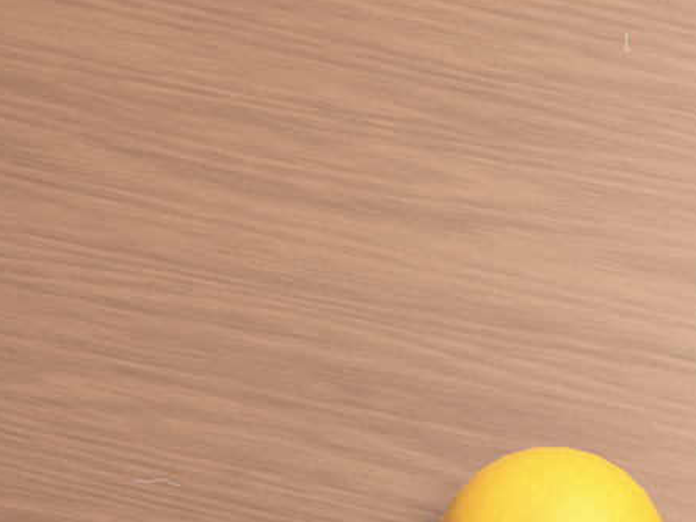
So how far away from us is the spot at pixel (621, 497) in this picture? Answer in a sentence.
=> The distance between the lens and the spot at pixel (621, 497) is 1.34 m.
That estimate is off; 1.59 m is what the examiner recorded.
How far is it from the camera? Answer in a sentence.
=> The spot at pixel (621, 497) sits 1.59 m from the camera.
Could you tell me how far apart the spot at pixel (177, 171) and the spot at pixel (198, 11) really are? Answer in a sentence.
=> As the crow flies, the spot at pixel (177, 171) to the spot at pixel (198, 11) is 0.06 m.
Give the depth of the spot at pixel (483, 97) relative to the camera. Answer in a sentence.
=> Relative to the camera, the spot at pixel (483, 97) sits at a depth of 1.7 m.
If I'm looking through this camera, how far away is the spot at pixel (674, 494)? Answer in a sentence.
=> The distance between the lens and the spot at pixel (674, 494) is 1.66 m.
